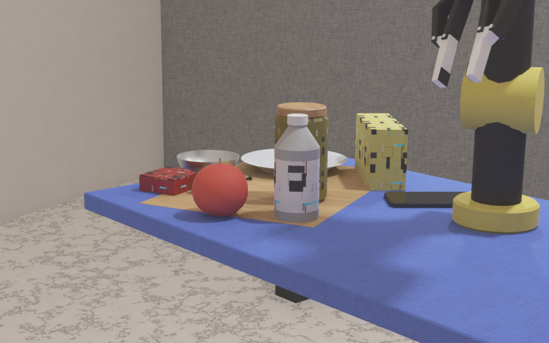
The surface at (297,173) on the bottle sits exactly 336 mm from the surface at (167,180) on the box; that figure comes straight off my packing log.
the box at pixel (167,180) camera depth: 1742 mm
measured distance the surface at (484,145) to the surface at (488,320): 472 mm
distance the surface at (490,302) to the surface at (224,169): 581 mm
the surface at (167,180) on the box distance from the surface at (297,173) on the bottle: 336 mm
